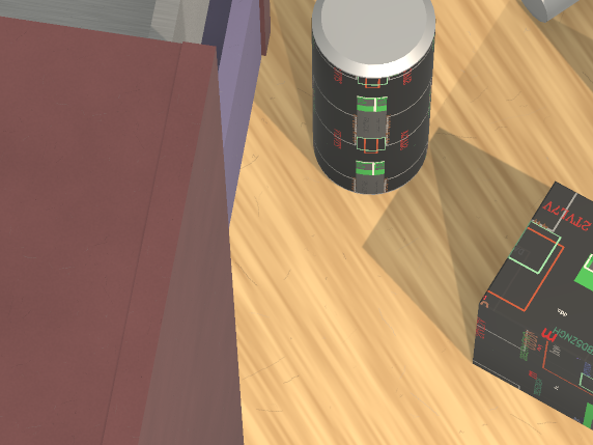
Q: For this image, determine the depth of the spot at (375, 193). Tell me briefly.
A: The spot at (375, 193) sits about 1.59 m away.
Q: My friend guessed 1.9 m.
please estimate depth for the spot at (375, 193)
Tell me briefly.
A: I'd say 1.59 m.
